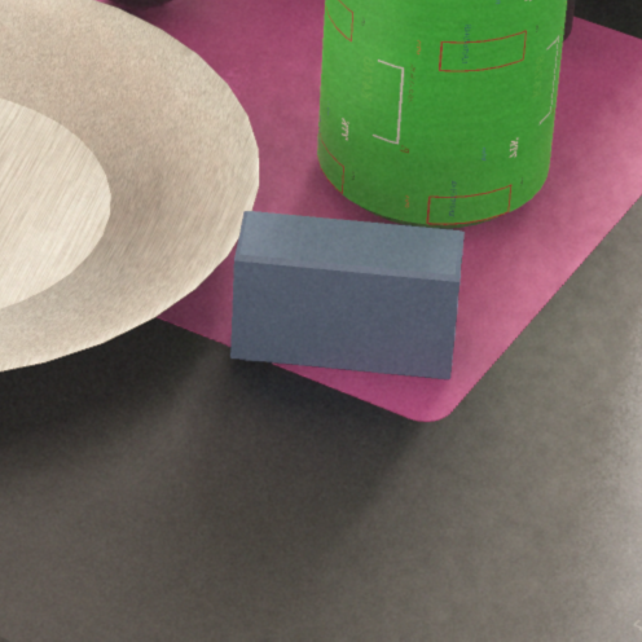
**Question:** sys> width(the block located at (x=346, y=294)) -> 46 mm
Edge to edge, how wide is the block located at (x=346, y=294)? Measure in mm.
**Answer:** 46 mm

